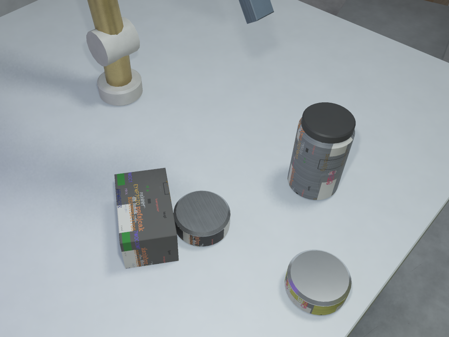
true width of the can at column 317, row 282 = 0.082 m
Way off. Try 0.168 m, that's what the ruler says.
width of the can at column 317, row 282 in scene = 0.168 m
